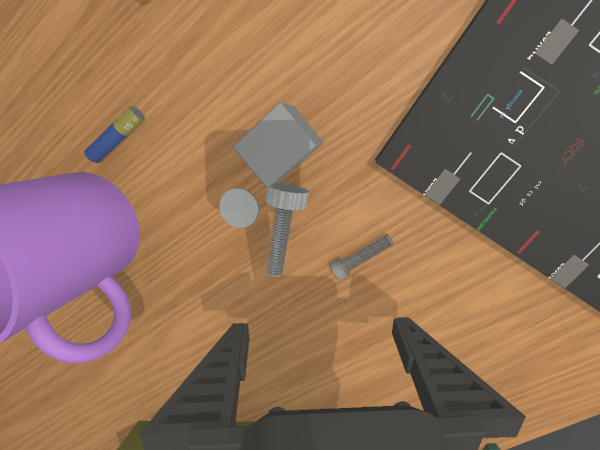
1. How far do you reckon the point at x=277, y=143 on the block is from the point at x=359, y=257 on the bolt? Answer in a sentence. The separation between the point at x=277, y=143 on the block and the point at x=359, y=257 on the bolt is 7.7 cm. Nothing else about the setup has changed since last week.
I get 7.7 cm.
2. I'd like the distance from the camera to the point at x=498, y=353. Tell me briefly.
Depth: 20.7 cm.
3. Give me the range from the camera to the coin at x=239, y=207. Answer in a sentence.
It's 20.8 cm away.
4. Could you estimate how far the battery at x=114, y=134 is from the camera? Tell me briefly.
Depth: 20.2 cm.
